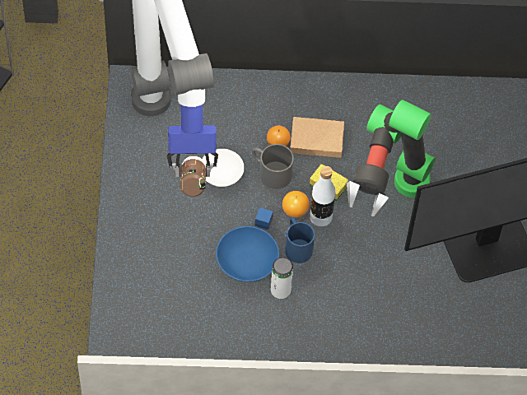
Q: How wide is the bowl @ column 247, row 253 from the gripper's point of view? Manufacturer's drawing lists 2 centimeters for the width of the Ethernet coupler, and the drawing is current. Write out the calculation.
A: Distance from the camera ≈ 452.1 cm
Endpoints: (220, 239), (272, 266)
Size in pixels = √((272 - 220)² + (266 - 239)²) = 59 px
Focal length ≈ 1730 px
Physical size = distance from the camera · size in pixels / focal length = 452.1 · 59 / 1730 = 15.4 cm
